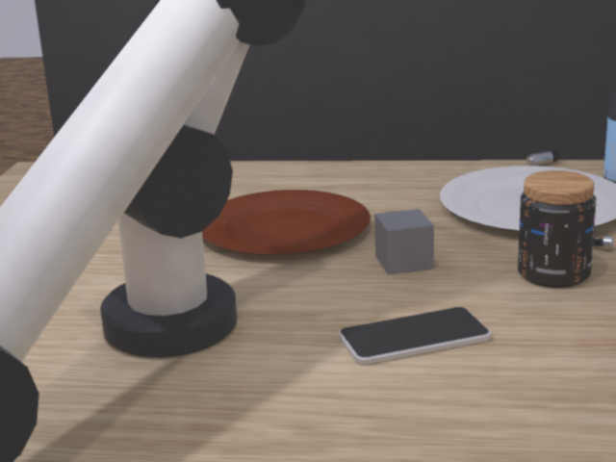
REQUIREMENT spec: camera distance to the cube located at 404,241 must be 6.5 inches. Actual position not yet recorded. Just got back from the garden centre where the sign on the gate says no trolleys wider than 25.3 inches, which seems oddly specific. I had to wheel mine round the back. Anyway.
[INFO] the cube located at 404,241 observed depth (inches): 46
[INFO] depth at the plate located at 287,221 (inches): 52.7
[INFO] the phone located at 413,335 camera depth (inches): 40.3
